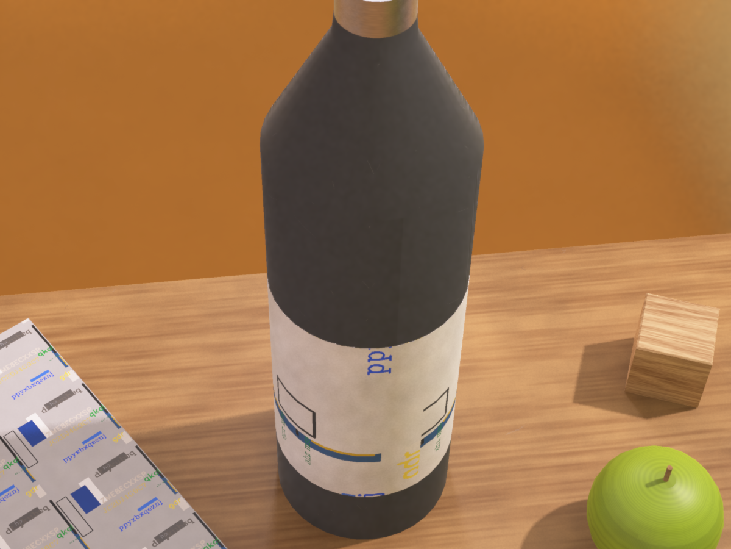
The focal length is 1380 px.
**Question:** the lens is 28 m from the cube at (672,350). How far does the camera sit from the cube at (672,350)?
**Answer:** 28 m can't be right. It looks like about 28.4 inches.

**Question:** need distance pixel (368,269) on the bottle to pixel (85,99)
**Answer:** 23.4 inches.

